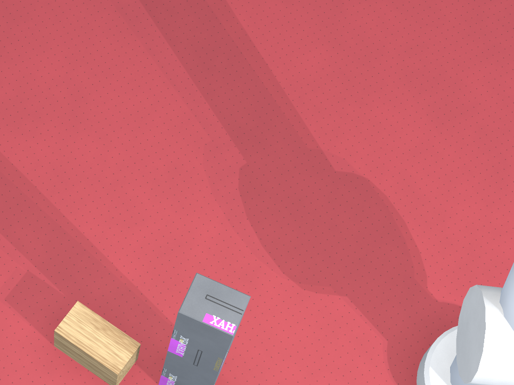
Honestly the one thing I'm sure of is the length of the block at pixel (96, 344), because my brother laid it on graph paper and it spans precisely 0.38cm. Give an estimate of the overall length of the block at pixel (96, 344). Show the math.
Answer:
0.38cm can't be right, so I'll go by the picture.
Depth ≈ 118.4 cm
Endpoints: (62, 320), (130, 368)
Size in pixels = √((130 − 62)² + (368 − 320)²) = 83 px
Focal length ≈ 1280 px
True size = depth × size in pixels / focal length = 118.4 × 83 / 1280 = 7.7 cm
